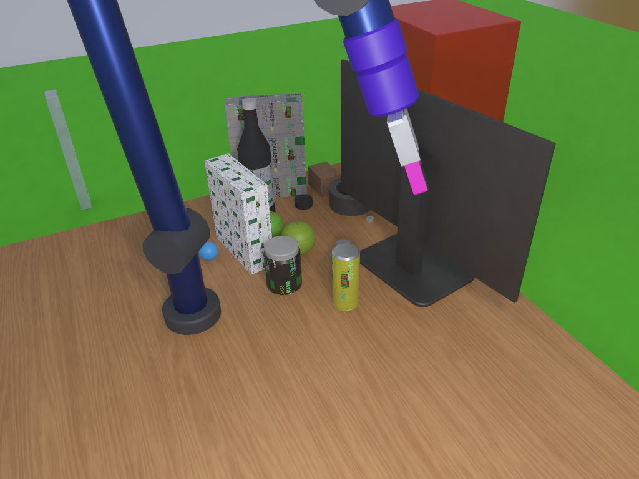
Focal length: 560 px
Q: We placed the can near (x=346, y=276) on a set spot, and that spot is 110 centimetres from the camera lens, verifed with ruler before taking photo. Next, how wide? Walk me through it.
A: Distance from the camera = 110.0 cm, as given
Opposite edges: (332, 277), (359, 277)
Apparent size = 359 - 332 = 27 px
Actual size = distance from the camera * apparent size / focal length = 110.0 * 27 / 560 = 5.3 cm
